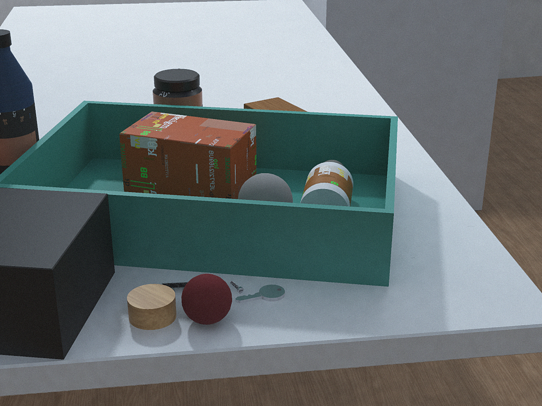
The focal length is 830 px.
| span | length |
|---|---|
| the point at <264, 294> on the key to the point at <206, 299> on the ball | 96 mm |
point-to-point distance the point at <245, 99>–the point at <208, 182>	477 mm
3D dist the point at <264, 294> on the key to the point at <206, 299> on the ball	96 mm
